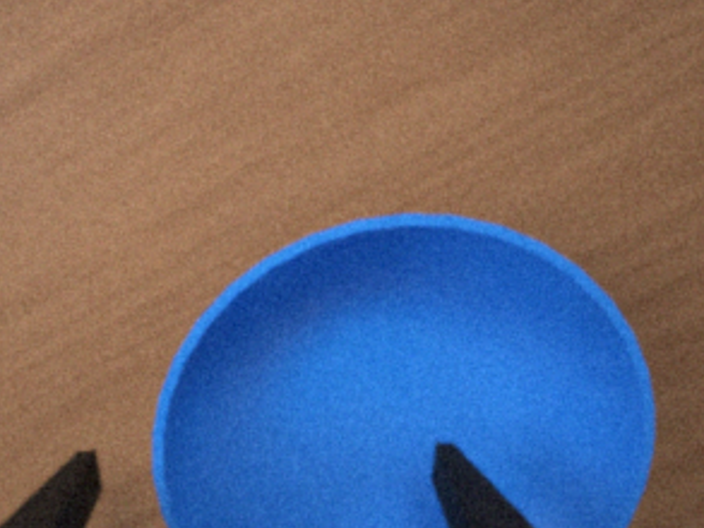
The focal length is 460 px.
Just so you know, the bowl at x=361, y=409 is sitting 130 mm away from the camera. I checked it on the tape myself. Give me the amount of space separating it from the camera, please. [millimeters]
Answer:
The bowl at x=361, y=409 is at a depth of 130 mm.
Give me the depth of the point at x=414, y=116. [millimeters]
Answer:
Relative to the camera, the point at x=414, y=116 sits at a depth of 116 mm.
